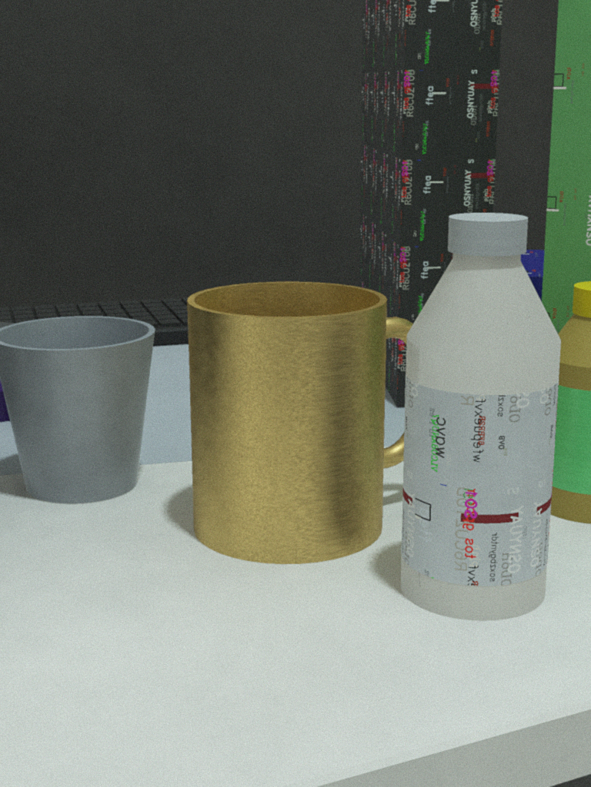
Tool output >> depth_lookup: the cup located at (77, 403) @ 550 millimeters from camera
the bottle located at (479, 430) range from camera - 425 millimeters
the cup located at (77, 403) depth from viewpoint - 550 millimeters
